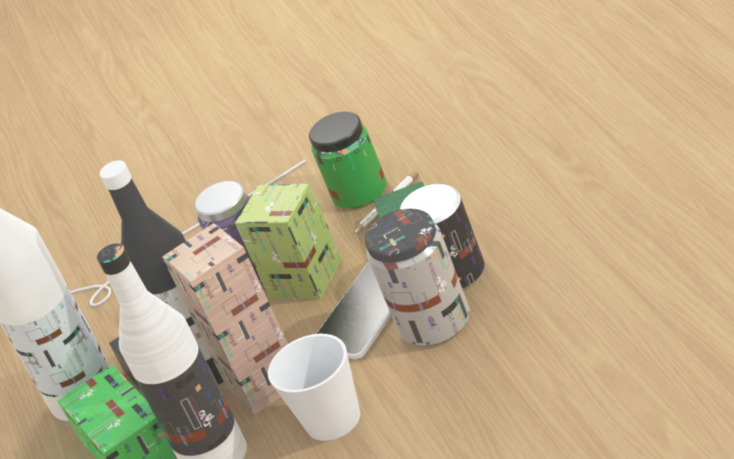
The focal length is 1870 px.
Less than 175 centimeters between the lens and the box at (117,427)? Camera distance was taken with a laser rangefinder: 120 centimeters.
Yes
